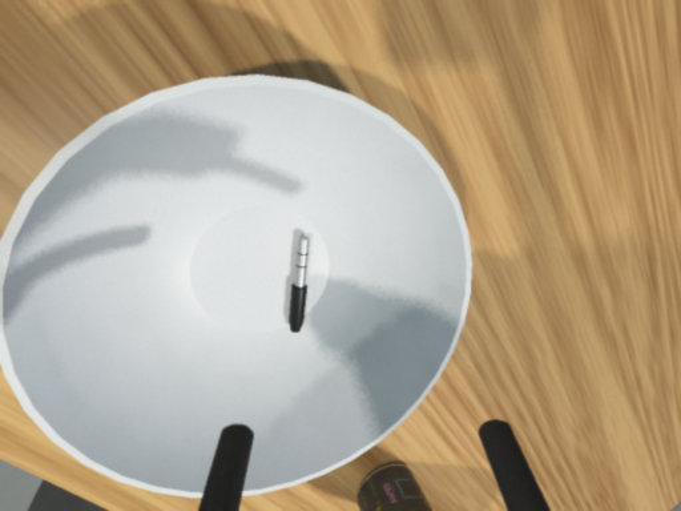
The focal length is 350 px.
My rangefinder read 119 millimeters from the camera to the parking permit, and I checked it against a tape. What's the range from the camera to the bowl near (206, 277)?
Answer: 194 millimeters.
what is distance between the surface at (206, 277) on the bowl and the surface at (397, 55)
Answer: 159 millimeters.
